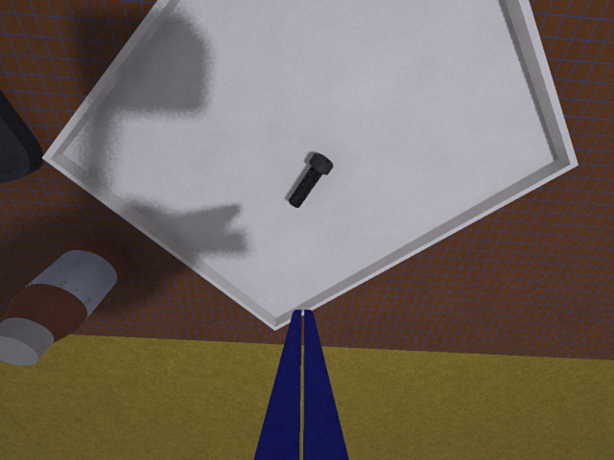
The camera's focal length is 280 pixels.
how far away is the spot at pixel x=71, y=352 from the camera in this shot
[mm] 1564 mm.
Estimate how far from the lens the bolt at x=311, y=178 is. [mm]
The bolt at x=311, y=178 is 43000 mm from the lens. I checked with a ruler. That 43000 mm doesn't fit this picture. I'd estimate 188 mm.
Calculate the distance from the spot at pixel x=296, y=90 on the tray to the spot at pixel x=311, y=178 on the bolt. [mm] 54 mm.
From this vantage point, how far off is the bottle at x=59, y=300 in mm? 187 mm.
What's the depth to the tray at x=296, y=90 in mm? 170 mm.
